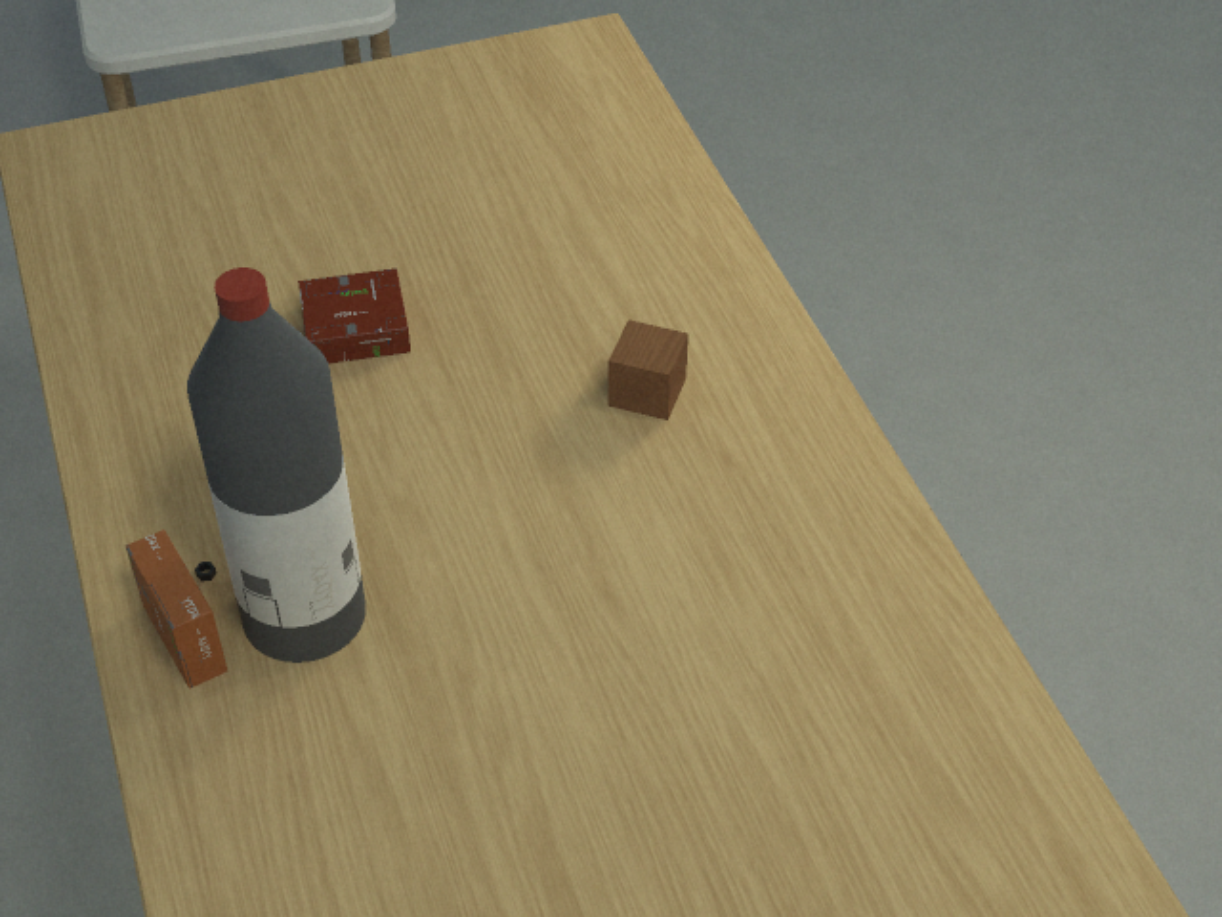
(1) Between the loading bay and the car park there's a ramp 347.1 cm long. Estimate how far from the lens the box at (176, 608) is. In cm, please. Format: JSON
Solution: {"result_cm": 119.9}
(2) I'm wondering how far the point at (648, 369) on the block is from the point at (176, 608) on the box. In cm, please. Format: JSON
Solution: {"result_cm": 40.5}
